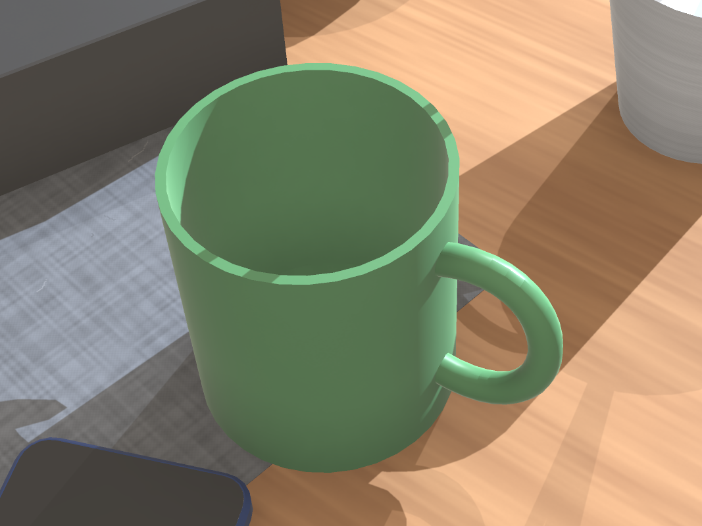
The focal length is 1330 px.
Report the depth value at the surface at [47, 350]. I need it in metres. 0.446
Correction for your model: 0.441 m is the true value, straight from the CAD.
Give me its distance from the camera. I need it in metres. 0.441
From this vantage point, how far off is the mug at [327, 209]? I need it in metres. 0.433
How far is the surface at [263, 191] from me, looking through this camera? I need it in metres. 0.419
